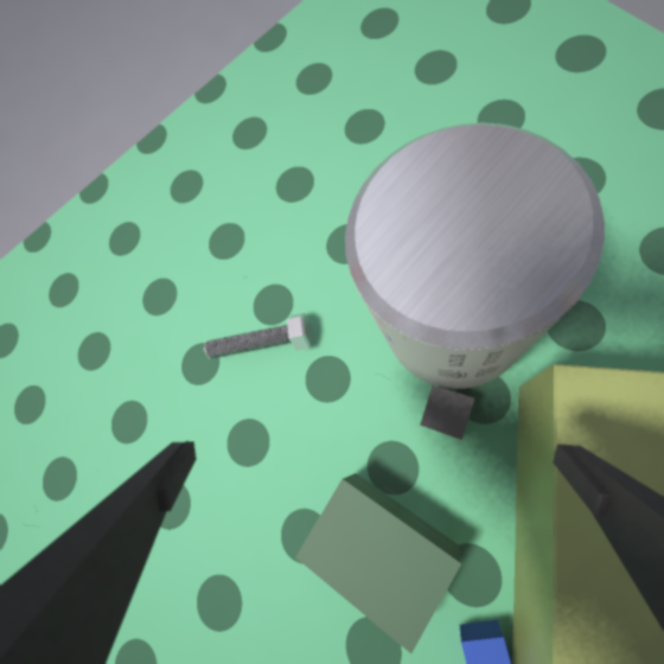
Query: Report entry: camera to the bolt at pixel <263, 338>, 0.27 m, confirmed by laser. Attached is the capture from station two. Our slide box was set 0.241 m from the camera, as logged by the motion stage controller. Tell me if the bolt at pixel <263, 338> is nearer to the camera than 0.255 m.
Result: nope
